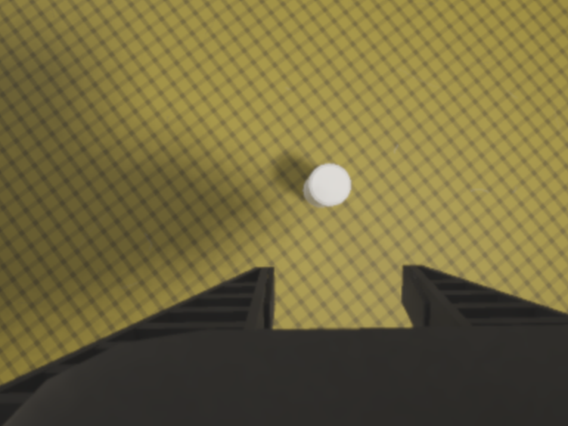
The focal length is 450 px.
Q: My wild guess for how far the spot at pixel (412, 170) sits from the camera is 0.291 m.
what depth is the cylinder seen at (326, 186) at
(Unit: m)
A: 0.219 m.
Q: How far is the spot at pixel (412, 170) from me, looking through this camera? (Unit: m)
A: 0.277 m.
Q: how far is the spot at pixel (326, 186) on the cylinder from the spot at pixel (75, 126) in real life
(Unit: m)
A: 0.163 m.
